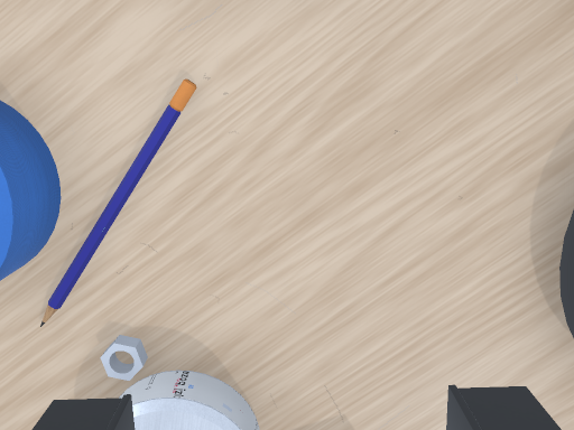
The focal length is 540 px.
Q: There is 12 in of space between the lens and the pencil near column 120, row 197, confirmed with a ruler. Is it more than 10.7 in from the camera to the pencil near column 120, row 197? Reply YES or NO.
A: YES
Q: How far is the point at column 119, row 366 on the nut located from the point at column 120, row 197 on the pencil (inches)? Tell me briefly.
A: Straight line: 4.2 in.
